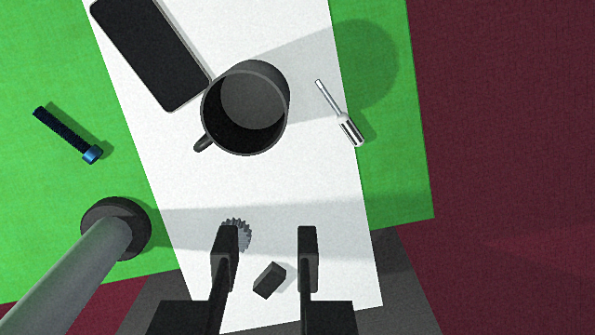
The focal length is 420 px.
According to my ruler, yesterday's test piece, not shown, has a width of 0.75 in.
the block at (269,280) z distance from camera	23 in
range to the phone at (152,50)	19 in
